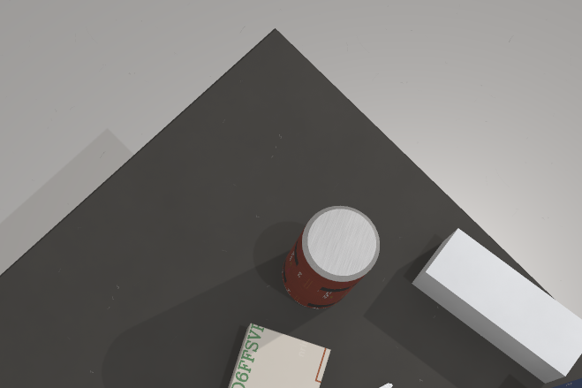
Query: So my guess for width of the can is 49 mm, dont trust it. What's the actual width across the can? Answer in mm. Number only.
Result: 63
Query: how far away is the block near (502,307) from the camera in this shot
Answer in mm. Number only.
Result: 977
